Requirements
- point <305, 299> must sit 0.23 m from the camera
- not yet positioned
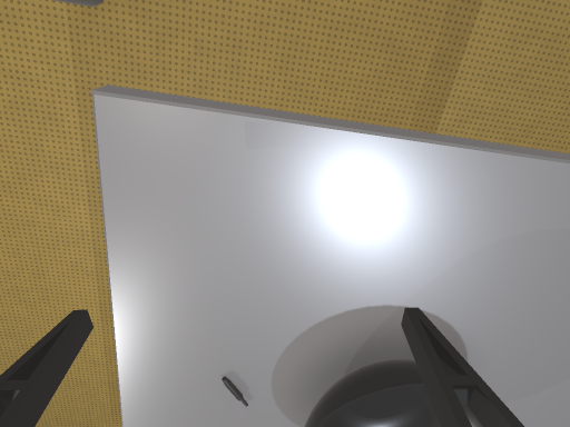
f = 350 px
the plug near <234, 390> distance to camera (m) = 0.338
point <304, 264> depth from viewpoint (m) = 0.28
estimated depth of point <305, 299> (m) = 0.298
